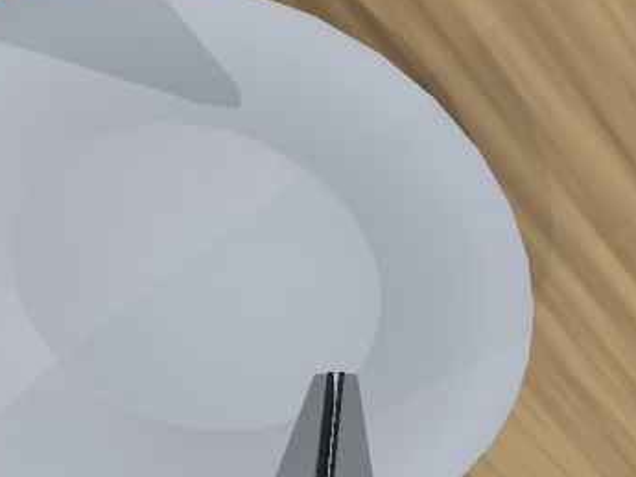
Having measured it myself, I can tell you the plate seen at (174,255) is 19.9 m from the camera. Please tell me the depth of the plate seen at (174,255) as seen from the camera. Roughly 19.9 centimetres. The 19.9 m figure must have the wrong number or unit.
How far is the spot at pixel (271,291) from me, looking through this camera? about 20.1 centimetres
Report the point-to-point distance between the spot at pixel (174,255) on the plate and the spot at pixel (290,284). about 2.8 centimetres
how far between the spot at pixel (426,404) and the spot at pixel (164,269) about 7.1 centimetres
